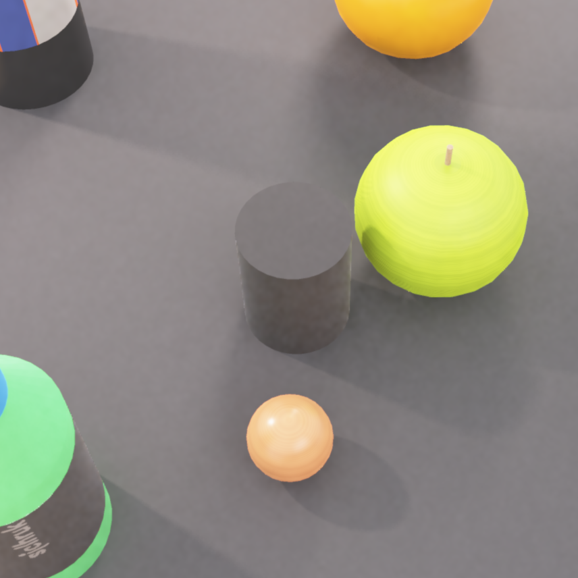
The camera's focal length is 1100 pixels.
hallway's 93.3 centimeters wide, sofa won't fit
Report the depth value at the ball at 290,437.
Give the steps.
Real span ≈ 3.2 cm
Endpoints: (259, 468), (320, 407)
Span in the image = sqrt((320 - 259)^2 + (468 - 407)^2) = 86 px
Distance = focal length * real span / span in the image = 1100 * 3.2 / 86 = 40.9 cm
